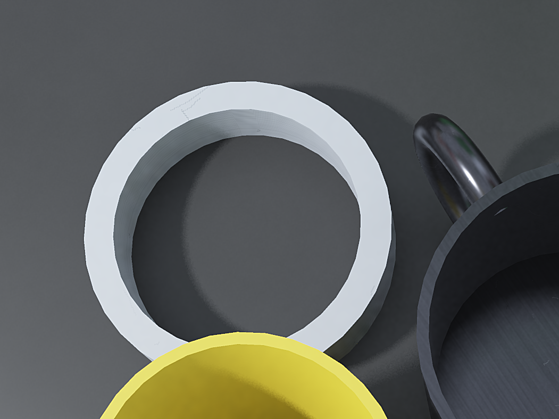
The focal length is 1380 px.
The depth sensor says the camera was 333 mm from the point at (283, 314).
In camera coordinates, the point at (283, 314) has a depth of 333 mm.
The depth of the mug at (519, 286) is 324 mm.
